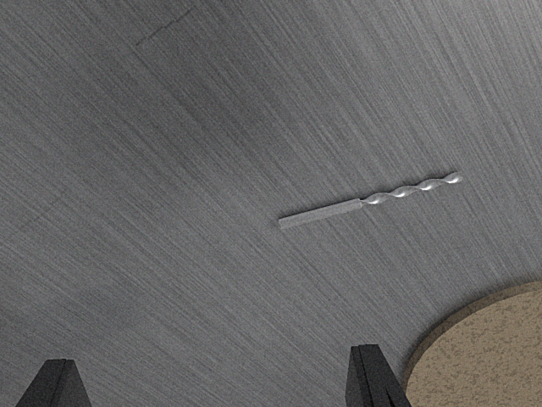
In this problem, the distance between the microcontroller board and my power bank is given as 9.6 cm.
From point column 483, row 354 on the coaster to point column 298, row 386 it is 6.9 cm.
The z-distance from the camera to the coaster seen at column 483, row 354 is 18.1 cm.
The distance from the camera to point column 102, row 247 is 14.3 cm.
